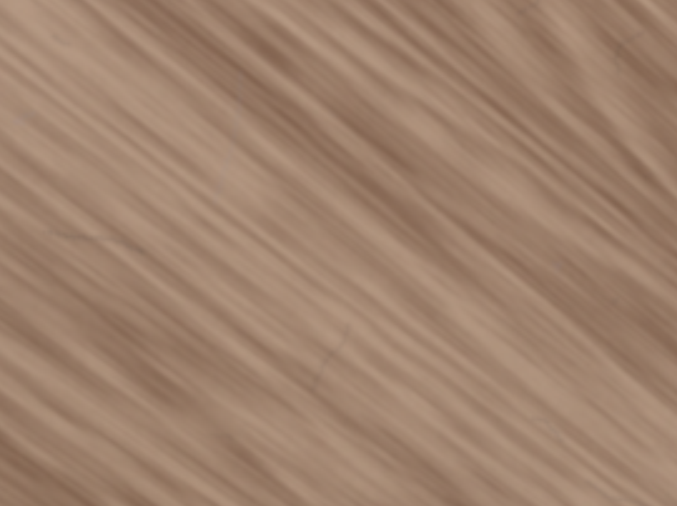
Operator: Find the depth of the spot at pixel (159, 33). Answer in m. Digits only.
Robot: 0.214
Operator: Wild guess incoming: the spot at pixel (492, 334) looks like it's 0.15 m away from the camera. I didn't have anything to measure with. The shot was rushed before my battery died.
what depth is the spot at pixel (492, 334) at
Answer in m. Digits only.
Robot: 0.222
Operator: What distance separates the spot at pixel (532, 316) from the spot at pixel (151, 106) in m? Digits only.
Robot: 0.072
